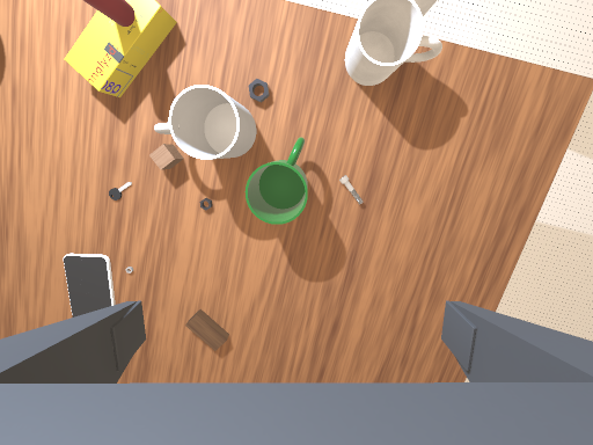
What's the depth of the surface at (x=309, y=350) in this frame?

about 519 millimetres

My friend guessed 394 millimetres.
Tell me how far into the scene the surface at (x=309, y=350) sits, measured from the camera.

about 519 millimetres

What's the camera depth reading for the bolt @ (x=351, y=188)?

about 442 millimetres

